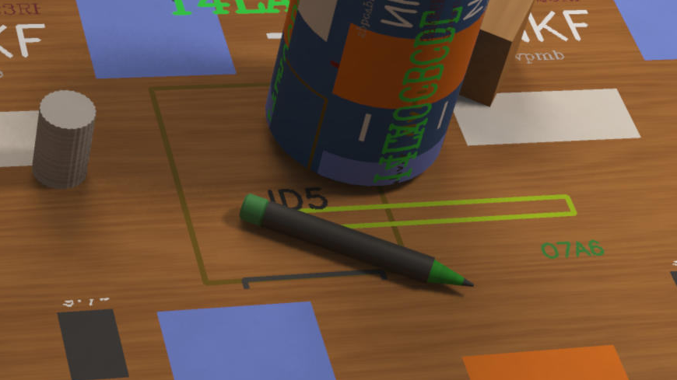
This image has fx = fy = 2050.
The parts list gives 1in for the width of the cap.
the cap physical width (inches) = 1
